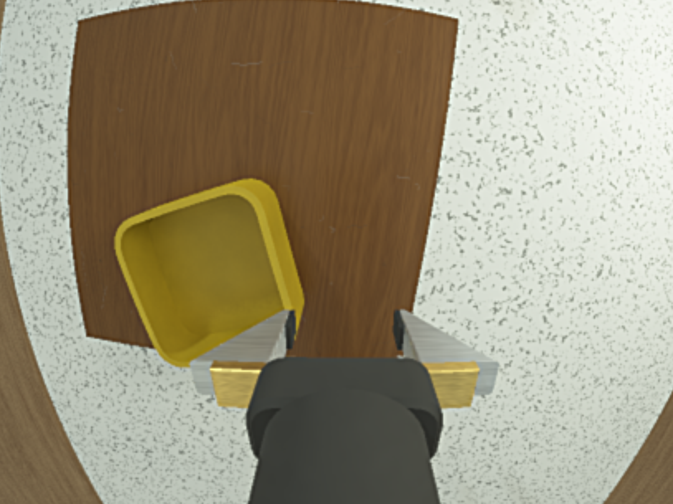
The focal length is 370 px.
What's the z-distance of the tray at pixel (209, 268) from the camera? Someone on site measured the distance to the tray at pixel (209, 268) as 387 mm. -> 387 mm.
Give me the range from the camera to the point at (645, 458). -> 1892 mm.
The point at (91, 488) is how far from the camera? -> 2087 mm.
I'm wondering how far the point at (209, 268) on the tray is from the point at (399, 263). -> 203 mm.
